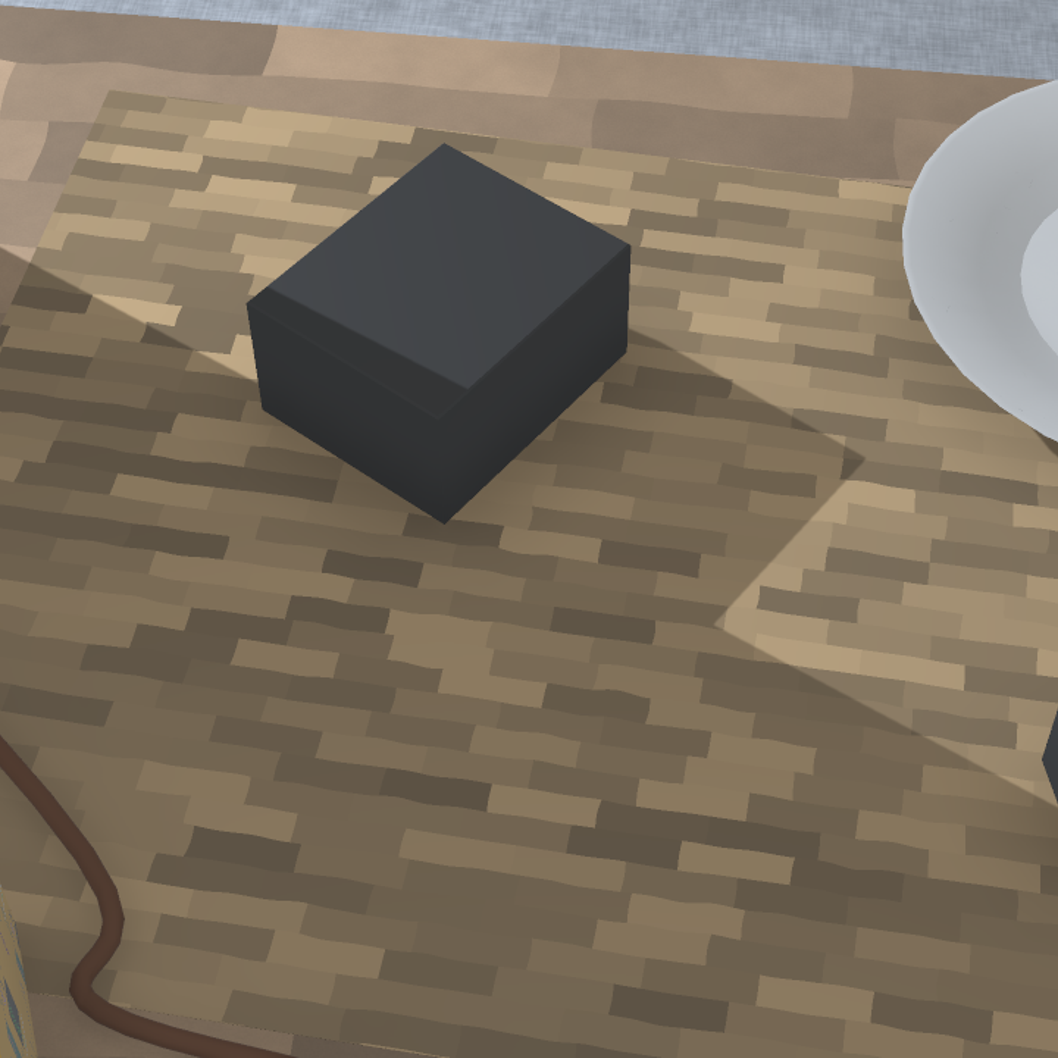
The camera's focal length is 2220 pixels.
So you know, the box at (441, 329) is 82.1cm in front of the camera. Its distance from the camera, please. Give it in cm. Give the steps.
Depth = 82.1 cm, as given
No estimate is needed, so the answer is 82.1 cm.
